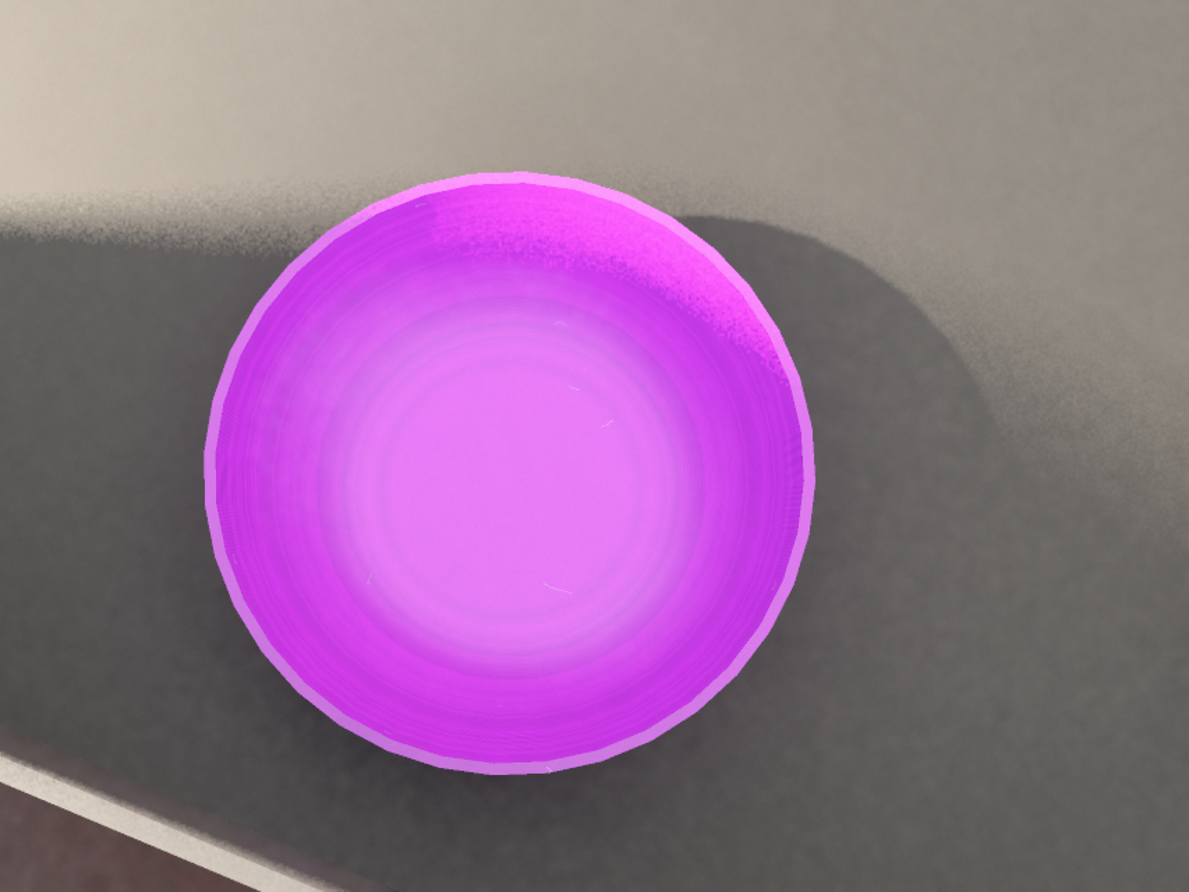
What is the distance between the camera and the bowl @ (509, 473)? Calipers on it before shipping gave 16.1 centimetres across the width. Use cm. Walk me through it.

Real size = 16.1 cm (as stated)
Edge pixels: (237, 337), (779, 608)
Size in pixels = √((779 − 237)² + (608 − 337)²) = 606 px
Focal length ≈ 2340 px
Depth = focal length × real size ÷ size in pixels = 2340 × 16.1 ÷ 606 = 62.2 cm
